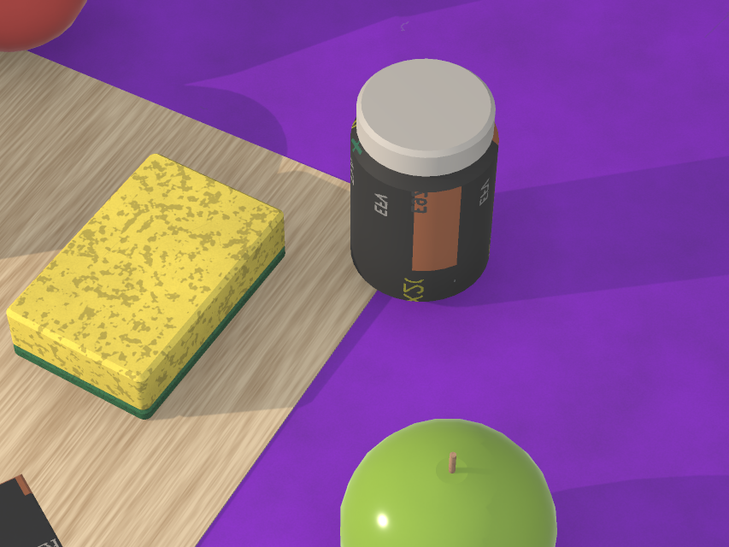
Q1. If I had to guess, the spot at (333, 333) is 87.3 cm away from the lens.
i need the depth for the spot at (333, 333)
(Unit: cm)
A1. 83.8 cm

